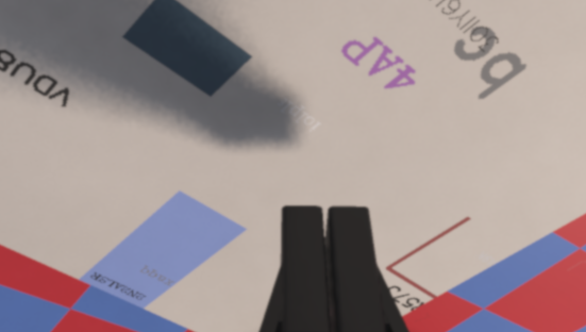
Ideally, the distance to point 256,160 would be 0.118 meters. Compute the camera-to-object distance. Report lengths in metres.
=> 0.146
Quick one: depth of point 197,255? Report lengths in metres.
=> 0.17
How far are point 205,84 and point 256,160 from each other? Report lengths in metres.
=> 0.025
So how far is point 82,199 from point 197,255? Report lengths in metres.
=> 0.035
